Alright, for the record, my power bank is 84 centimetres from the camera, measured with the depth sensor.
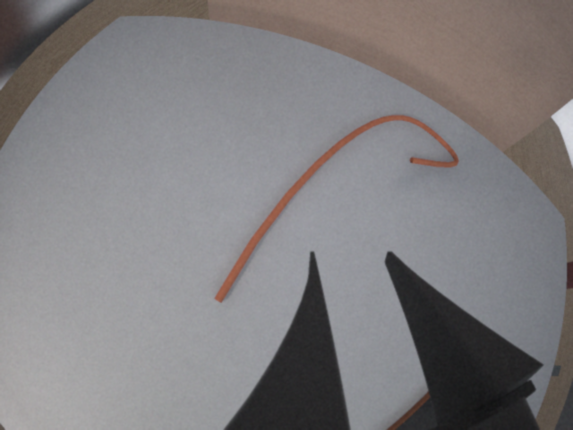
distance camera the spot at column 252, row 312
About 17 centimetres.
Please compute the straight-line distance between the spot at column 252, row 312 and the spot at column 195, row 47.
About 32.2 centimetres.
